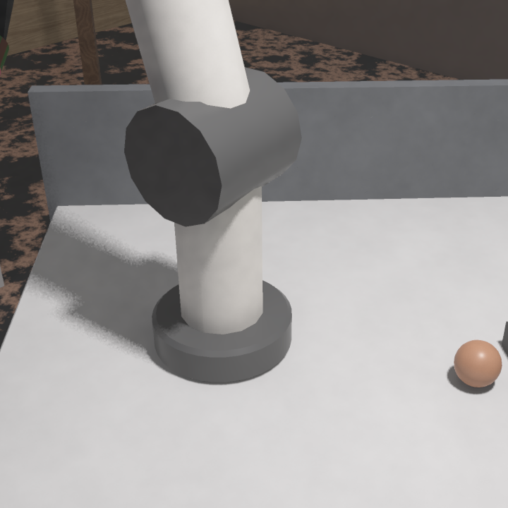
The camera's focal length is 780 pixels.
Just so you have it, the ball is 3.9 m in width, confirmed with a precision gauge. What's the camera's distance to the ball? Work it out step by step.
3.9 m can't be right, so I'll go by the picture.
True size: about 3.9 cm
Edge pixels: (454, 363), (502, 363)
Size in pixels = 502 - 454 = 48 px
Distance = focal length * true size / size in pixels = 780 * 3.9 / 48 = 63.4 cm
